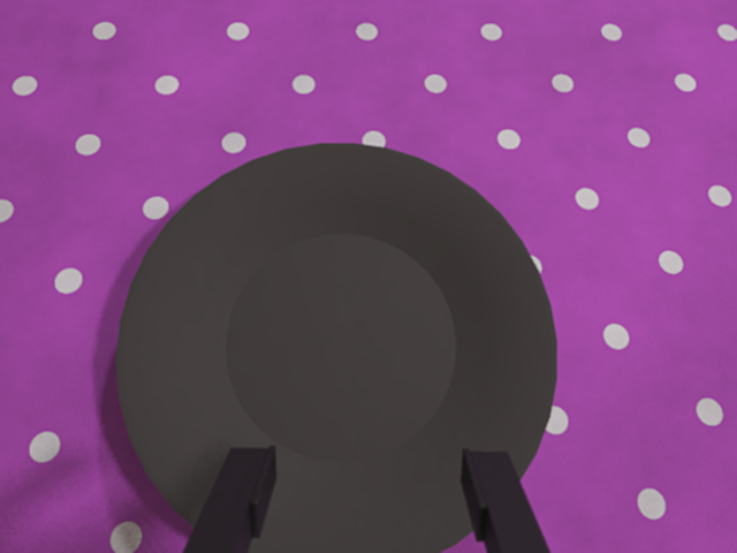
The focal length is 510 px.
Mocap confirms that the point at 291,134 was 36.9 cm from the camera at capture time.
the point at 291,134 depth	36.9 cm
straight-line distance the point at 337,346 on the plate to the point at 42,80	29.3 cm
